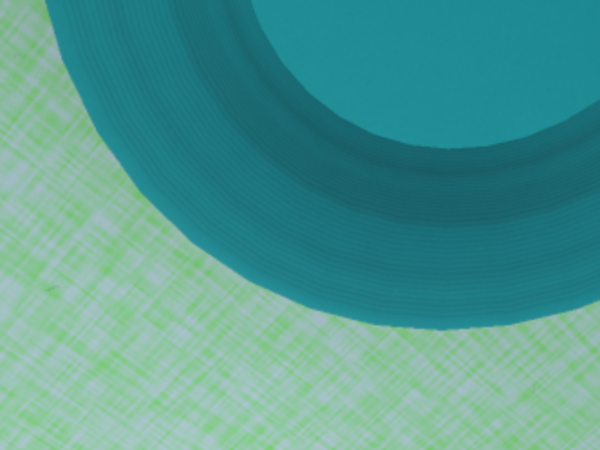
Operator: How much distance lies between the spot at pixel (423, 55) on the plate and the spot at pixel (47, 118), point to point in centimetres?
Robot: 8 cm
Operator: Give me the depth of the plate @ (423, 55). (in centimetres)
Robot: 19.1 cm
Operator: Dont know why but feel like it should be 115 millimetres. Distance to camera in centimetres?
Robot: 19.1 cm
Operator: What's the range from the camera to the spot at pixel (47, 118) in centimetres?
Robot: 18.5 cm
